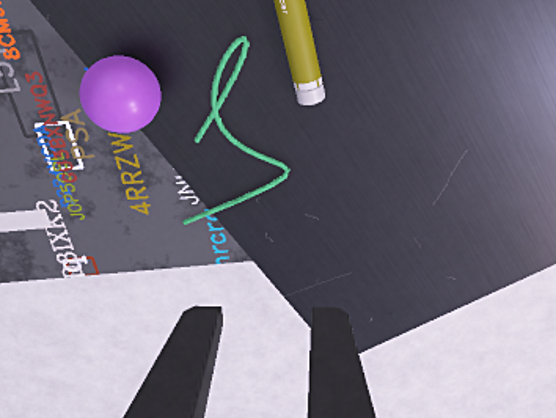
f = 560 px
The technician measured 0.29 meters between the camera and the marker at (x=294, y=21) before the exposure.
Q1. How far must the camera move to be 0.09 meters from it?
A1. Going by the figure you gave, it's 0.2 meters.

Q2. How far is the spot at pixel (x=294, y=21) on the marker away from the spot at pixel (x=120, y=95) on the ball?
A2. 0.097 meters

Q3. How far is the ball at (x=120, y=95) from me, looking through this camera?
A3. 0.293 meters from the camera.

